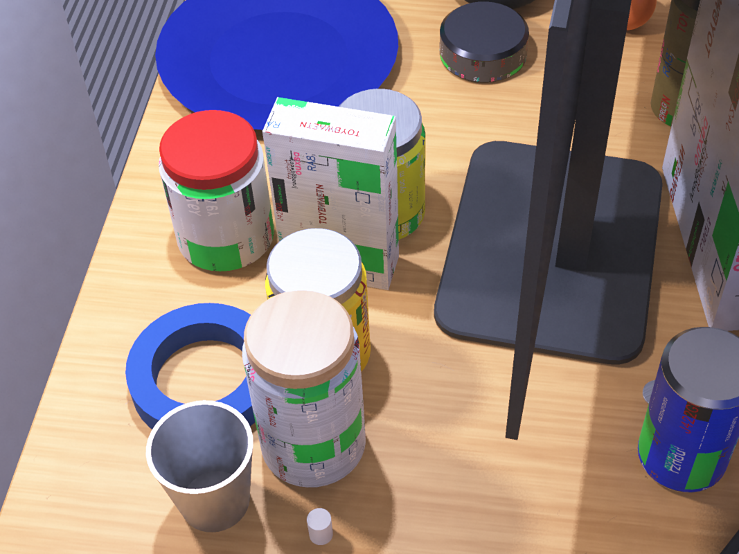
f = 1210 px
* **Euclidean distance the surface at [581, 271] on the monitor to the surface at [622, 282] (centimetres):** 3.4
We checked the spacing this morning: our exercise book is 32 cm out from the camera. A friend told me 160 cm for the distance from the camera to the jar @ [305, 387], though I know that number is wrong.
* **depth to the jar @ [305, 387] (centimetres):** 78.6
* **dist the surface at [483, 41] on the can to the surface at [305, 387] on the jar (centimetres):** 48
